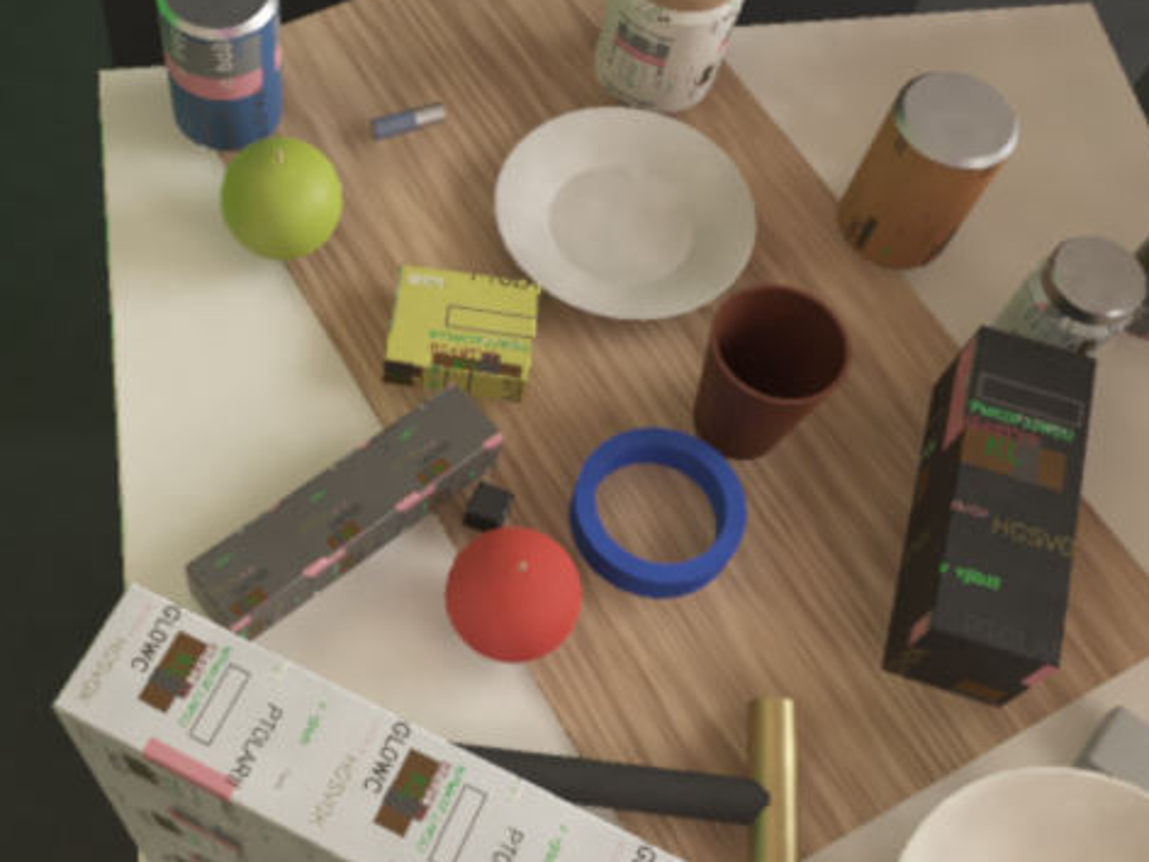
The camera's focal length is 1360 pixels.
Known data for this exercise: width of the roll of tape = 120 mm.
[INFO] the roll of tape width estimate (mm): 120
